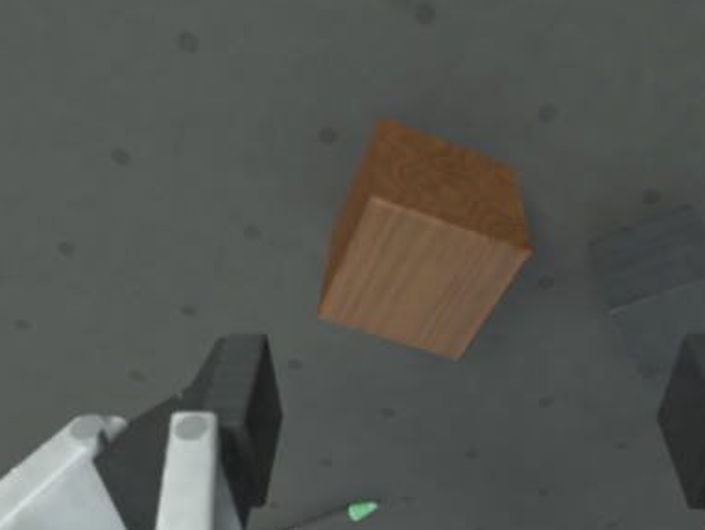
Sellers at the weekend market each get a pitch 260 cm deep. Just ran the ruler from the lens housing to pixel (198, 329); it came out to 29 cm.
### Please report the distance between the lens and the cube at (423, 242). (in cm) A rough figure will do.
19 cm

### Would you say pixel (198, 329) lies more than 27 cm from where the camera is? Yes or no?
yes

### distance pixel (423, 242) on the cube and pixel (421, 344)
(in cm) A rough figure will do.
4 cm

